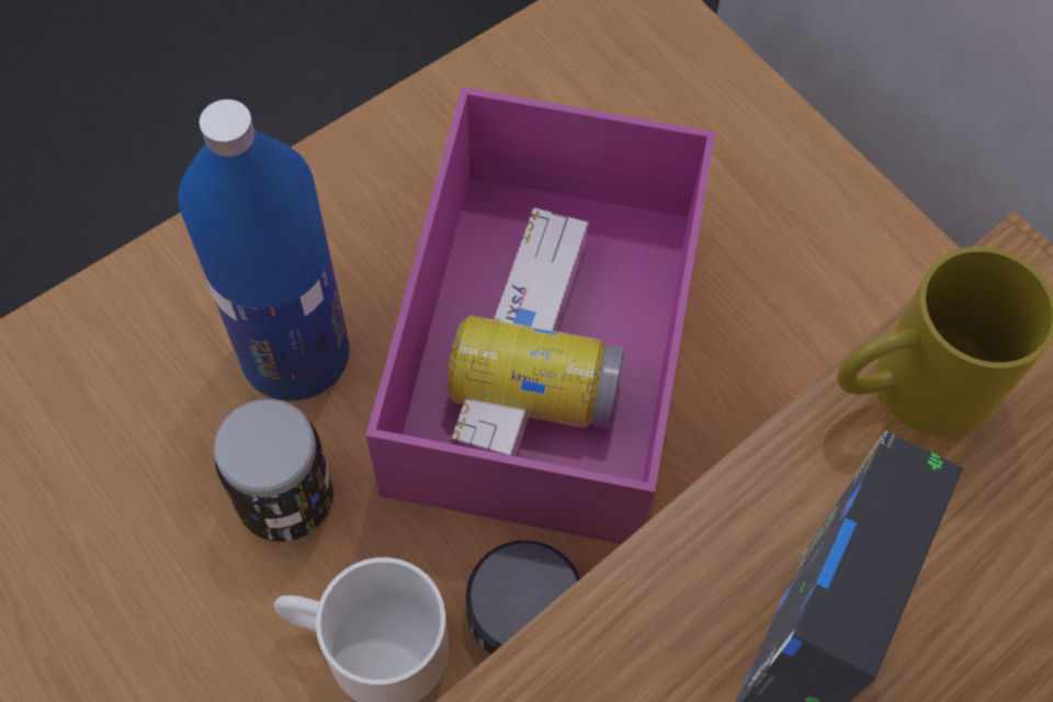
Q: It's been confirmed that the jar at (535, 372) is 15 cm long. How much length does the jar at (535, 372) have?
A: 15 cm.
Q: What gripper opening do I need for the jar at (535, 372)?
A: 7.9 cm wide.
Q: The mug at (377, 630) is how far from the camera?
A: The depth is 116.6 cm.
